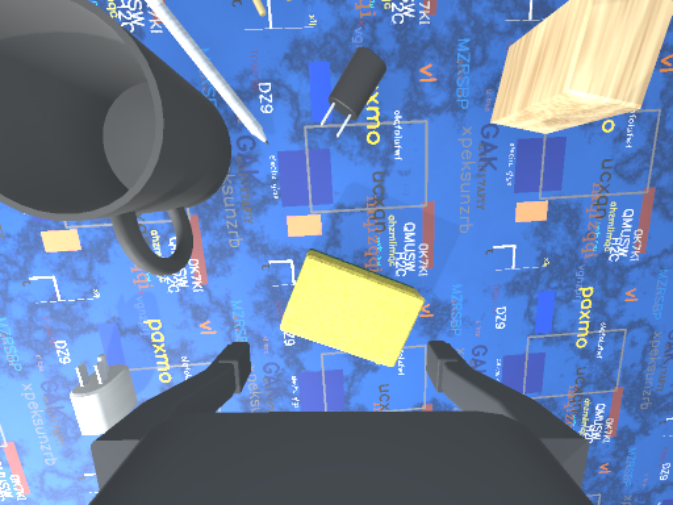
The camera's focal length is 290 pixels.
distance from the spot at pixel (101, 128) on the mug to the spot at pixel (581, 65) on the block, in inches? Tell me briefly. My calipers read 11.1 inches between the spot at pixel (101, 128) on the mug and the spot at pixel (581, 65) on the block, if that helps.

11.1 inches

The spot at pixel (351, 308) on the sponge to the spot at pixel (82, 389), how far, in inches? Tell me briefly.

Straight line: 7.7 inches.

